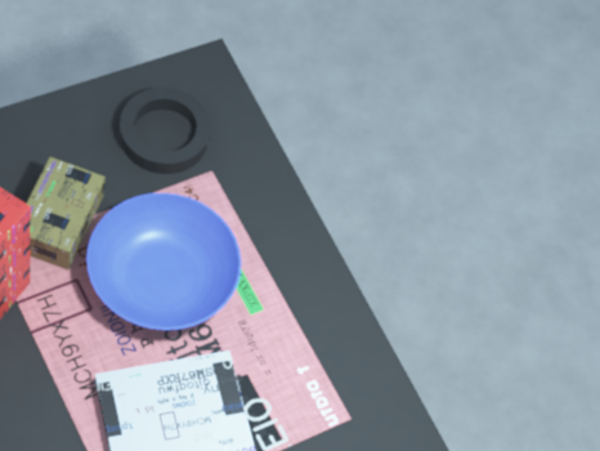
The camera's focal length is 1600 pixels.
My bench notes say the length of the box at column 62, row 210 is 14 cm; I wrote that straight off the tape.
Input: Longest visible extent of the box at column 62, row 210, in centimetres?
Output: 14 cm.
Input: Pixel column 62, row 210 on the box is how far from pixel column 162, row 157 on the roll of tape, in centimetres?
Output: 18 cm.
